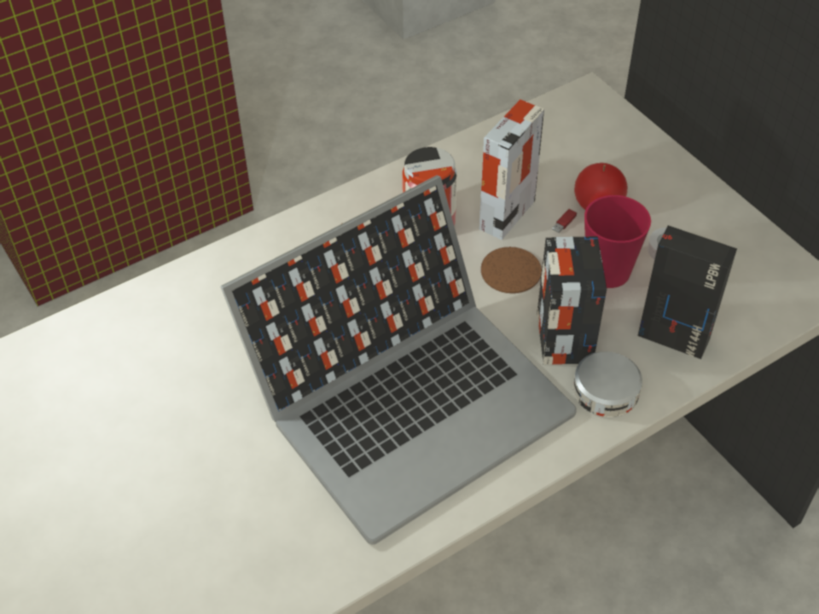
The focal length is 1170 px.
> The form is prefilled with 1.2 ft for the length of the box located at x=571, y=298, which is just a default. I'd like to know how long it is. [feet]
0.6 ft
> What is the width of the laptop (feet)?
1 ft
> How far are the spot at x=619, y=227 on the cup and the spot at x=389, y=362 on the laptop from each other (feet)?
1.2 ft
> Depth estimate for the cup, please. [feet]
5.3 ft
